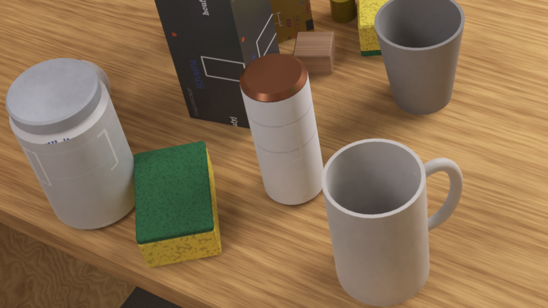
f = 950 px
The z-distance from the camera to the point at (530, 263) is 29 inches.
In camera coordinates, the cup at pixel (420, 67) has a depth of 32 inches.
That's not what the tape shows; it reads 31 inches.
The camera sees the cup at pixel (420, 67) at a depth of 31 inches.
